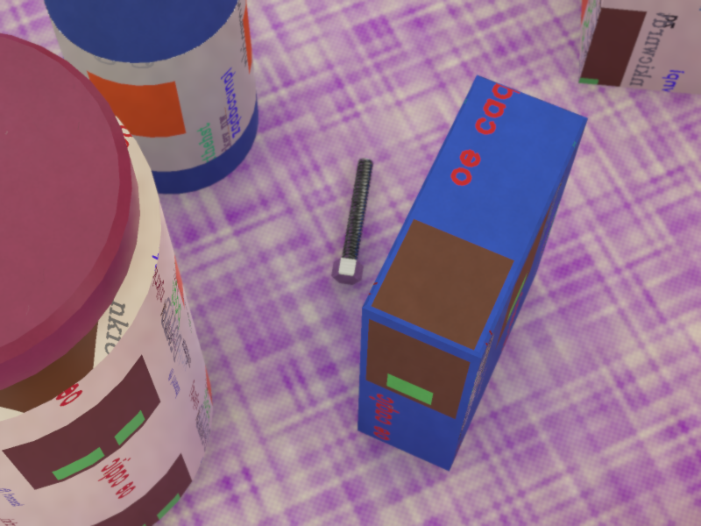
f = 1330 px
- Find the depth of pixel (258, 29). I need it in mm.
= 429
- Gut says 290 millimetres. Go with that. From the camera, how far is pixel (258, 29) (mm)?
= 429
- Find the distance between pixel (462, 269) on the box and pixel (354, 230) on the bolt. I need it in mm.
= 104
